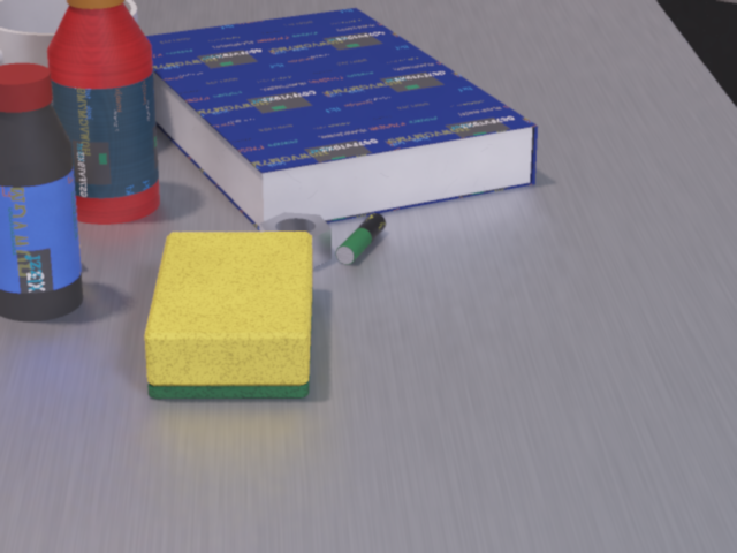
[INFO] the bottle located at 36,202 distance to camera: 76.7 cm
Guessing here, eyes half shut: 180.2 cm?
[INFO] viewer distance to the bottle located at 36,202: 76.7 cm
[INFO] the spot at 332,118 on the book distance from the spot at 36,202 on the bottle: 22 cm
